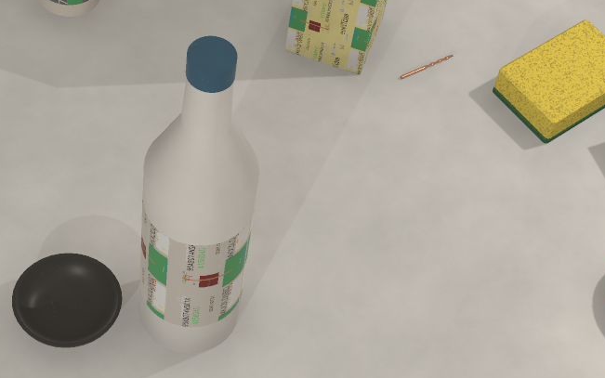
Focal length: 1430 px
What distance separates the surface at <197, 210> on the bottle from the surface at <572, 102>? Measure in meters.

0.428 metres

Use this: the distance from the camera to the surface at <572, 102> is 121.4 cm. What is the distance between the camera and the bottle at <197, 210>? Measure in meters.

0.919 metres

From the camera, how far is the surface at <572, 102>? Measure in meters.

1.214 metres

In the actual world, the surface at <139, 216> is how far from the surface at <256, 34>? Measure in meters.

0.219 metres

